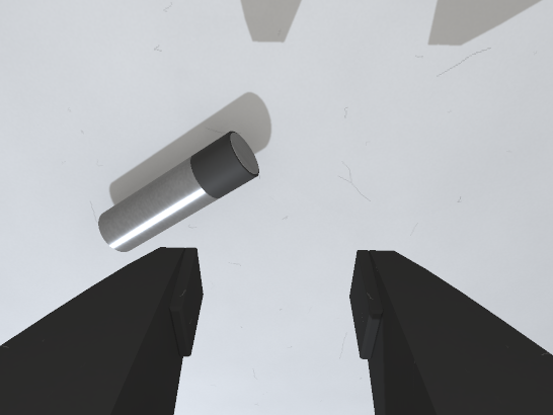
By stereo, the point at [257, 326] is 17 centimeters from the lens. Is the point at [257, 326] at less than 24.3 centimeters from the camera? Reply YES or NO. YES
